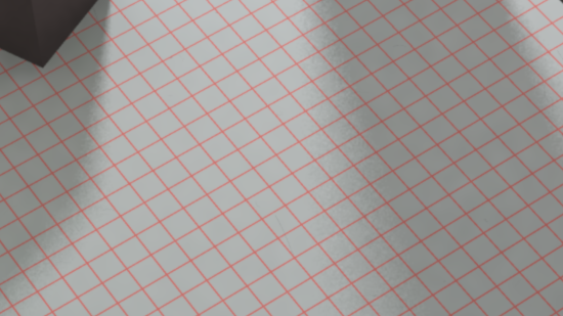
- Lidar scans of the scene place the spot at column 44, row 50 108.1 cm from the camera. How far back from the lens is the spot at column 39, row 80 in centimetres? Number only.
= 108.5
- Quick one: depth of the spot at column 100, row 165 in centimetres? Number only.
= 105.2
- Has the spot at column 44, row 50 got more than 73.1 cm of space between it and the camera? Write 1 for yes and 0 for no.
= 1
